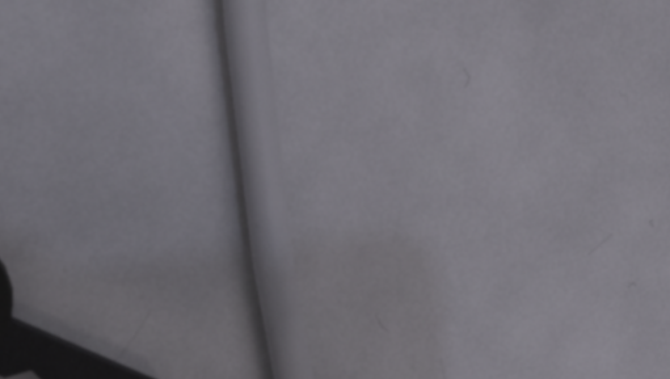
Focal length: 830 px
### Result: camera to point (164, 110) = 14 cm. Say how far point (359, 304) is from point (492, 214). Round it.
Roughly 3 cm.

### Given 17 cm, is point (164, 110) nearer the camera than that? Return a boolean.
True

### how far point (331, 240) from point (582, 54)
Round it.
Roughly 6 cm.

